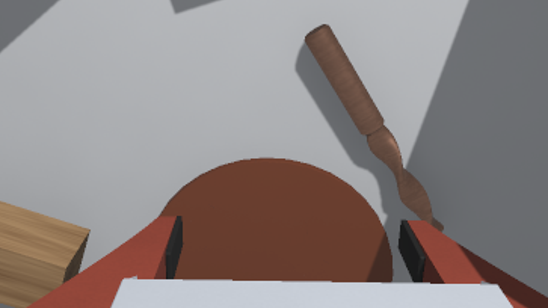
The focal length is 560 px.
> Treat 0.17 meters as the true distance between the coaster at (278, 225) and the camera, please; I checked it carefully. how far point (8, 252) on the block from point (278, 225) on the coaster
0.08 meters
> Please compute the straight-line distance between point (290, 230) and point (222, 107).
0.04 meters
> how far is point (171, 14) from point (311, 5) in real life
0.04 meters
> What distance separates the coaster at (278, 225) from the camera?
0.17 meters
